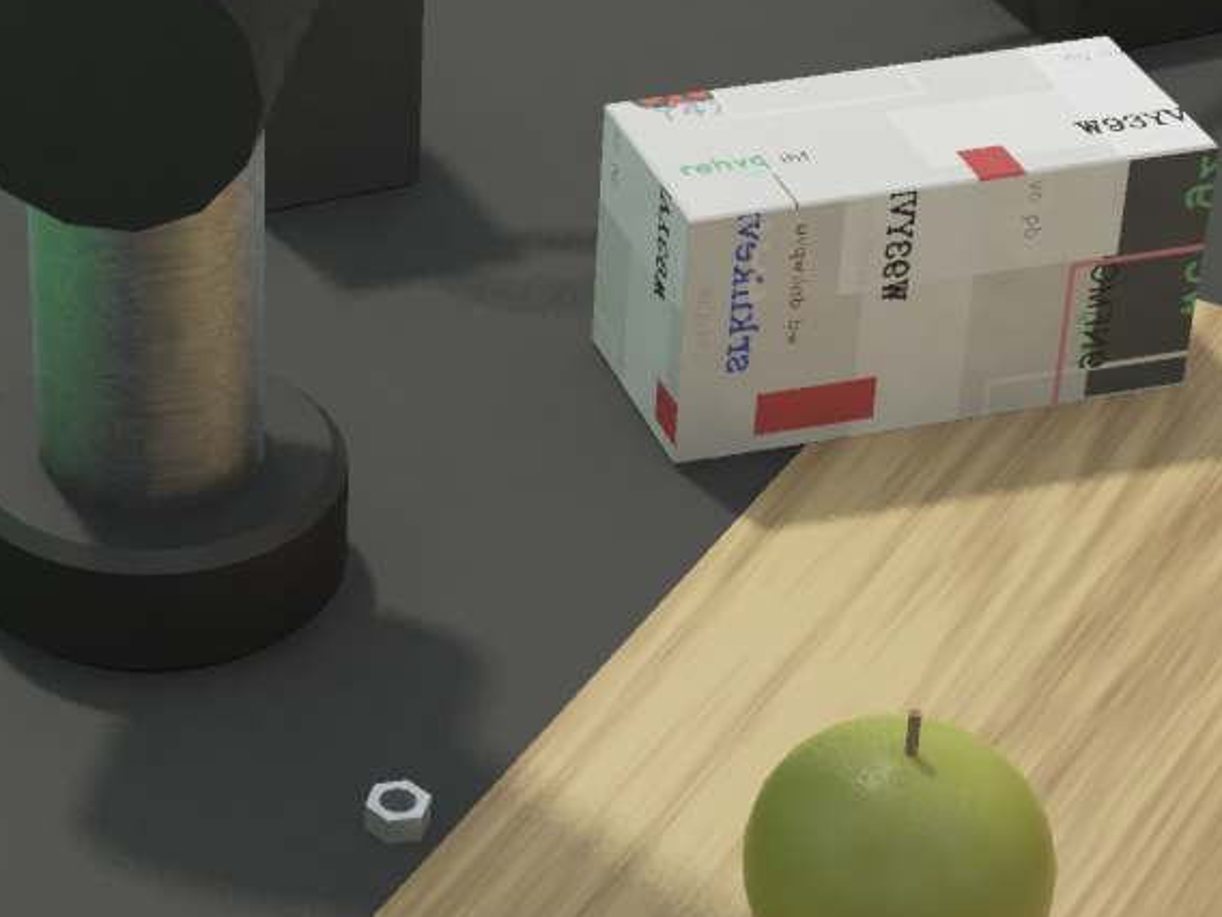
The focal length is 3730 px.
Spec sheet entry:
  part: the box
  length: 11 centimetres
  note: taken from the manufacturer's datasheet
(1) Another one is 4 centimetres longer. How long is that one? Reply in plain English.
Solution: Going by the figure you gave, it's 15 centimetres.
